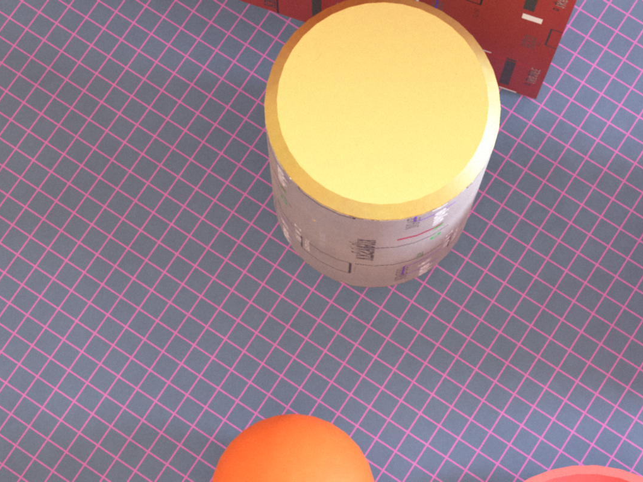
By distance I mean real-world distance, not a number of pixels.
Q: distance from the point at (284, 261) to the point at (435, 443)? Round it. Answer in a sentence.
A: The distance is about 0.09 meters.
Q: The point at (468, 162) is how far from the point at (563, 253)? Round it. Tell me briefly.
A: approx 0.12 meters
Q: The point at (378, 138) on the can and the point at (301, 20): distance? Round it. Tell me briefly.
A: Straight line: 0.14 meters.
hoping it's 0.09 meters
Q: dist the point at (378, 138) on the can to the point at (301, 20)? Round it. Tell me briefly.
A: Roughly 0.14 meters.
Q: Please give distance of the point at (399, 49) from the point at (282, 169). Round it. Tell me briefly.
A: 0.05 meters or so.
